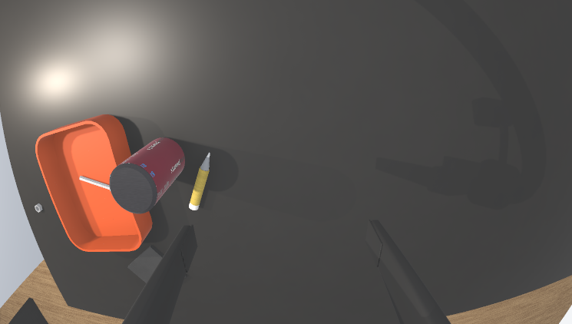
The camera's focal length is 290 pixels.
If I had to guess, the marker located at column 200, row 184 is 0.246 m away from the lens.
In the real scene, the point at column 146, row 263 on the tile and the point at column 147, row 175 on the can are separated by 0.274 m, point to point.
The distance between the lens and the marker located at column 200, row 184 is 0.413 m.
